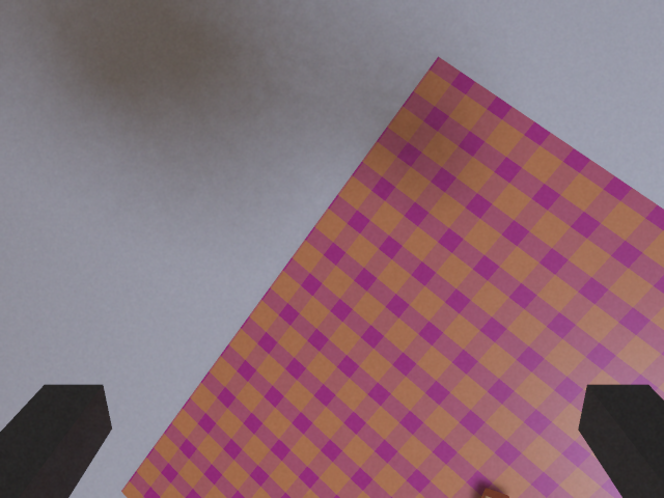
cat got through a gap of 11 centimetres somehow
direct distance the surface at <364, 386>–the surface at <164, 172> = 14.4 centimetres
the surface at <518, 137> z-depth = 19.8 centimetres
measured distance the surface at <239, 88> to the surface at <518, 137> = 12.9 centimetres
